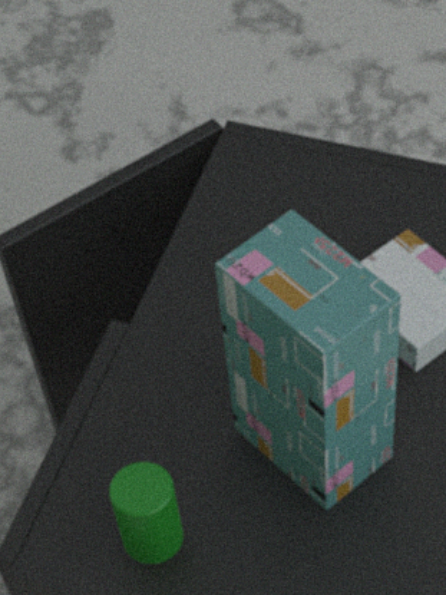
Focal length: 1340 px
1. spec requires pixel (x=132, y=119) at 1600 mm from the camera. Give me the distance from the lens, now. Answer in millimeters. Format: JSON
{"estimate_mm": 1519}
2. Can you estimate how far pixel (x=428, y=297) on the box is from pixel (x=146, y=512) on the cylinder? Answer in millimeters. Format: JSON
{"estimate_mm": 268}
